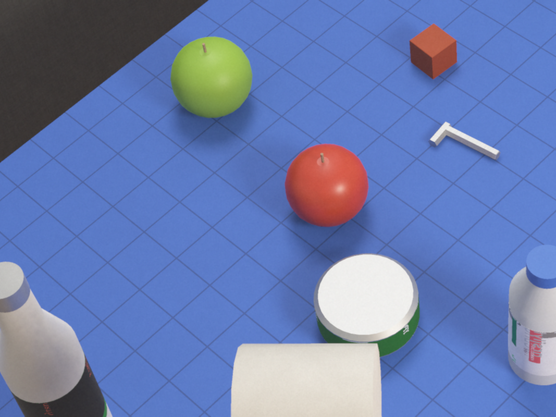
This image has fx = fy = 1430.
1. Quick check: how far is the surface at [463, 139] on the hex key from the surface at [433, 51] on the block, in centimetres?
9.3
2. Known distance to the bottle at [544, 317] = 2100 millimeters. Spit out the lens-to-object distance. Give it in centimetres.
210
